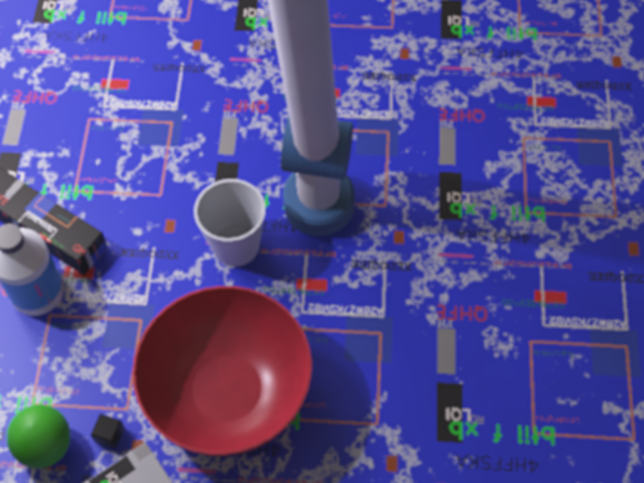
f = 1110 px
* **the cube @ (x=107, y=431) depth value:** 119.4 centimetres
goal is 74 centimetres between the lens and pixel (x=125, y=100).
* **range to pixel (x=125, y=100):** 143.3 centimetres
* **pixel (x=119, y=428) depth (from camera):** 120.2 centimetres
